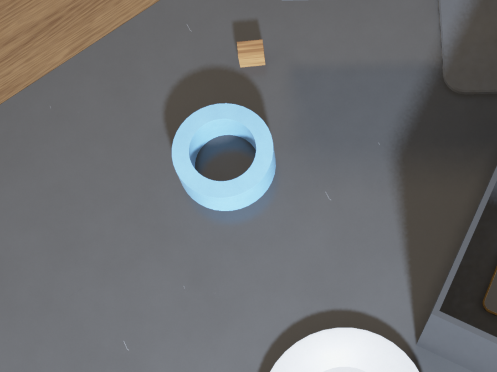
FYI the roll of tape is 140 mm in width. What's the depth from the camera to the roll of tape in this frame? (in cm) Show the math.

Actual size = 14.0 cm (given)
Opposite edges: (178, 175), (271, 138)
Size in the image = √((271 − 178)² + (175 − 138)²) = 100 px
Focal length ≈ 930 px
Depth = focal length × actual size ÷ size in the image = 930 × 14.0 ÷ 100 = 130.2 cm
